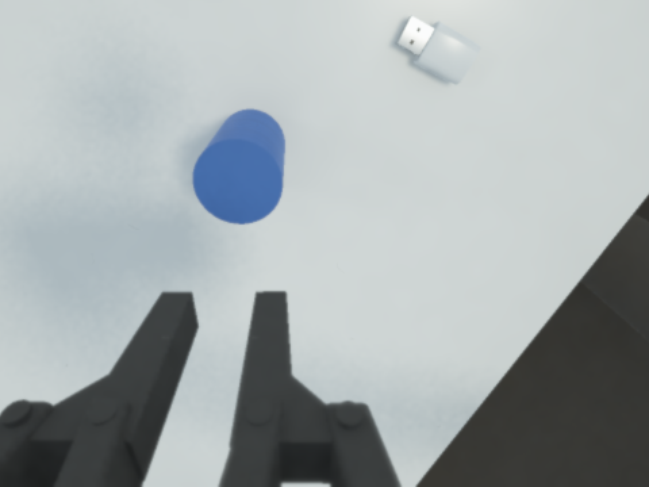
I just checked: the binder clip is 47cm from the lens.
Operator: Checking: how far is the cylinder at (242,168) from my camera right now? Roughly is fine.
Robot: 14cm
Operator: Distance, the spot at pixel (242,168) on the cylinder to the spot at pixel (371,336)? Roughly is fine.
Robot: 17cm
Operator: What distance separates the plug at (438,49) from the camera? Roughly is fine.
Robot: 17cm
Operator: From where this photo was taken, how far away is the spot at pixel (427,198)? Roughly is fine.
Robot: 22cm
